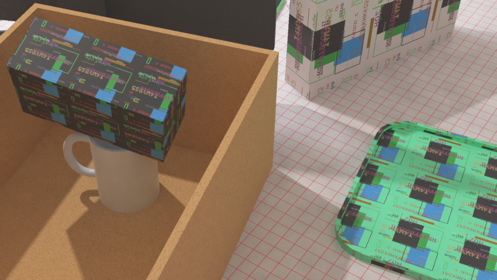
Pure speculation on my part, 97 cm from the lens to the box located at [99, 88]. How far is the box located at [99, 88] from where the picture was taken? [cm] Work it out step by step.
True size ≈ 18.3 cm
Endpoints: (11, 56), (182, 119)
Size in pixels = sqrt((182 - 11)^2 + (119 - 56)^2) = 182 px
Focal length ≈ 720 px
Depth = focal length * true size / size in pixels = 720 * 18.3 / 182 = 72.4 cm
